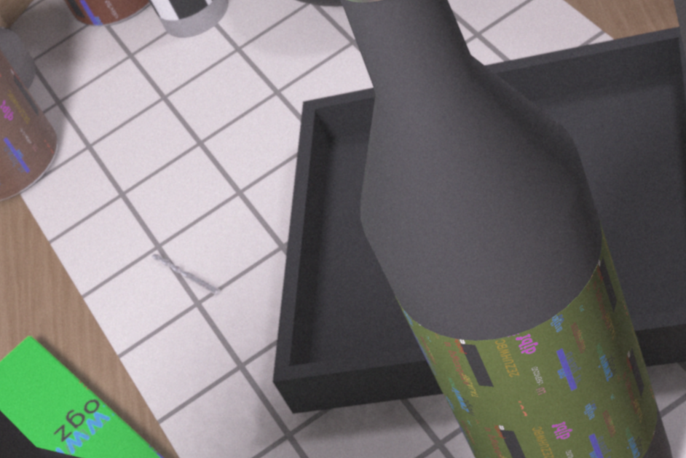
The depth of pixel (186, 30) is 91.6 centimeters.
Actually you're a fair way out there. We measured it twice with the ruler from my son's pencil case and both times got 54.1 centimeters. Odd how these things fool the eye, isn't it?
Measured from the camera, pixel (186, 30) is 54.1 centimeters away.
